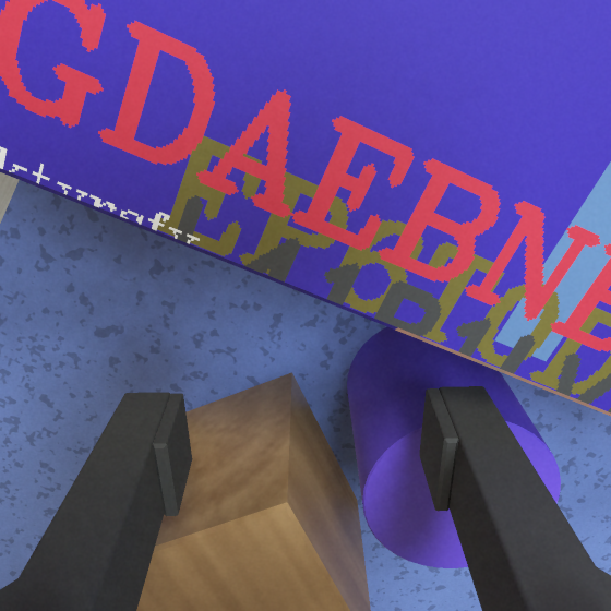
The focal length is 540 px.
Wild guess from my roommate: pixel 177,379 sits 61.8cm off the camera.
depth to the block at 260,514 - 10.9cm
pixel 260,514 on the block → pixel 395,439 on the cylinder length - 3.1cm
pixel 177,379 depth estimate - 15.5cm
